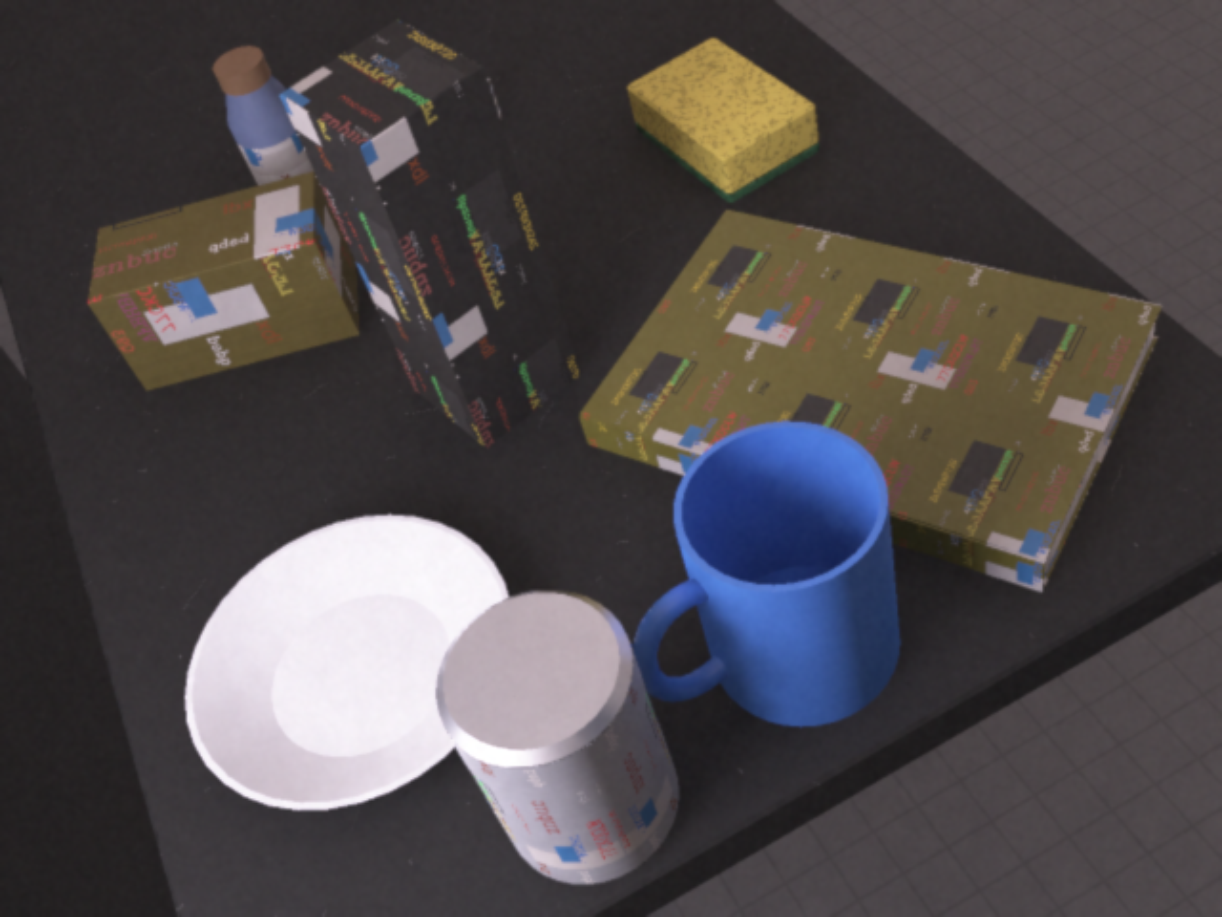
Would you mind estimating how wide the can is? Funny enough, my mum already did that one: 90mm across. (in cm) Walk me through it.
Actual size = 9.0 cm, as given
Answer: 9.0 cm
